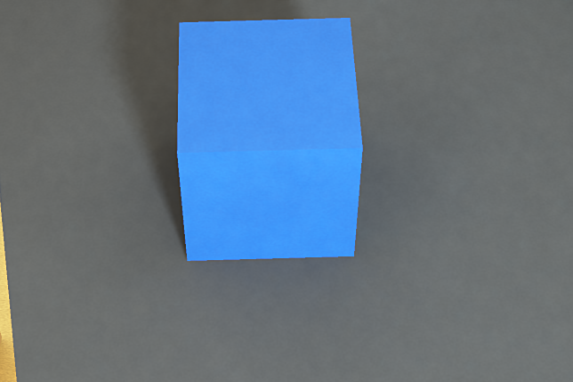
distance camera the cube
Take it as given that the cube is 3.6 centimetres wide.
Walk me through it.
Real size ≈ 3.6 cm (from the question)
Endpoints: (177, 141), (361, 136)
Size in pixels = sqrt((361 - 177)^2 + (141 - 136)^2) = 184 px
Focal length ≈ 1300 px
Depth = focal length * real size / size in pixels = 1300 * 3.6 / 184 = 25.4 cm
